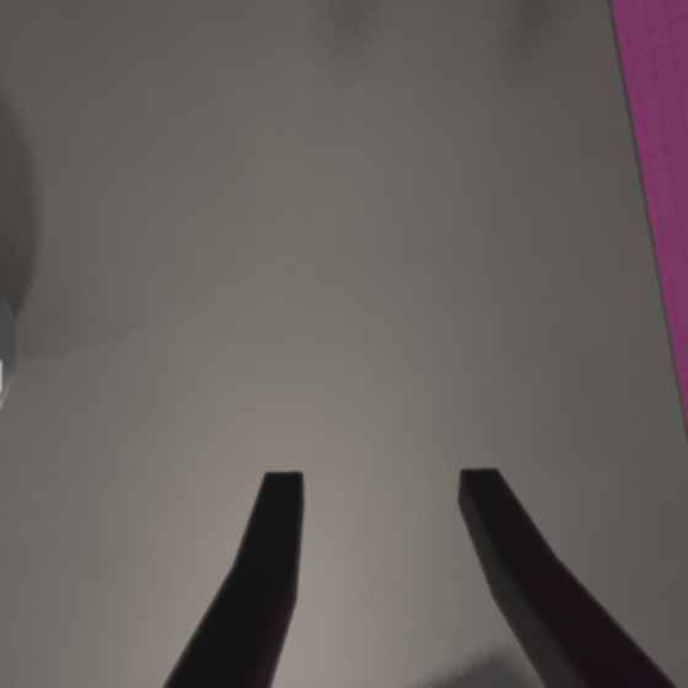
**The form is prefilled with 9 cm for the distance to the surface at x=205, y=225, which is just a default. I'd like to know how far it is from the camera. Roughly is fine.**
16 cm

